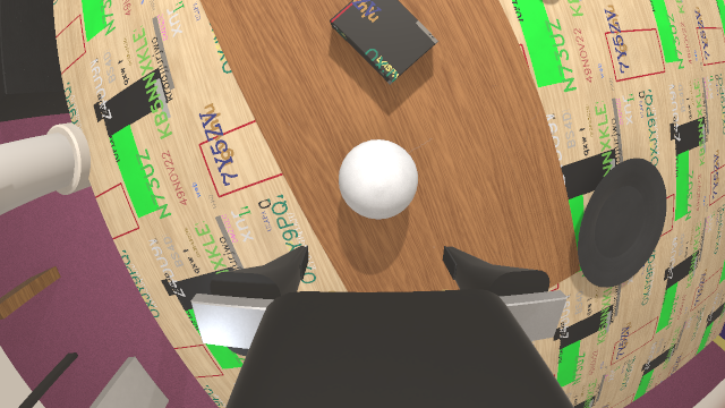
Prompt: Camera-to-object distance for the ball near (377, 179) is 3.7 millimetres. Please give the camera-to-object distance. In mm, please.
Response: It looks closer to 238 millimetres, so I'd double-check that 3.7 millimetres.

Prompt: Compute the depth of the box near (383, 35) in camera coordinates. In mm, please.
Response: Roughly 245 millimetres.

